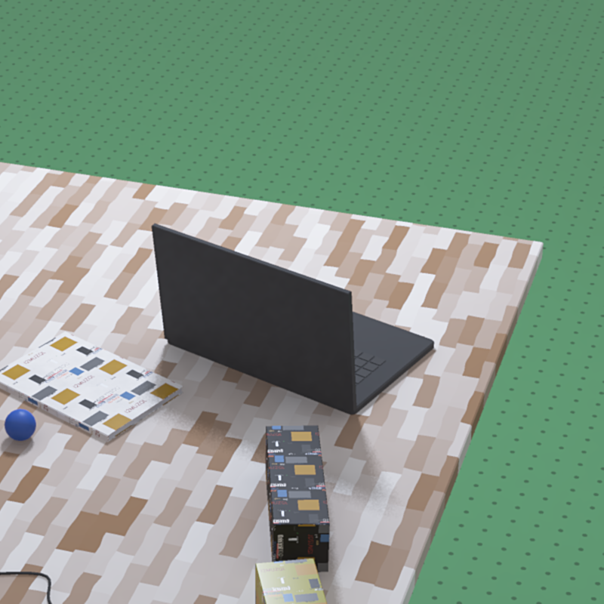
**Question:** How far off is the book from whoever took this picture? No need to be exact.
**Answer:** 2.6 m

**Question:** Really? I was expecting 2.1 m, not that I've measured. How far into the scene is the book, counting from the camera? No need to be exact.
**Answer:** 2.6 m

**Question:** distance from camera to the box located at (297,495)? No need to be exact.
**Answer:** 2.3 m

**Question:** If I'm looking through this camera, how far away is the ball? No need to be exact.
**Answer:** 2.5 m

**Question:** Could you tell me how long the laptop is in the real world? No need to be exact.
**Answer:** 0.4 m

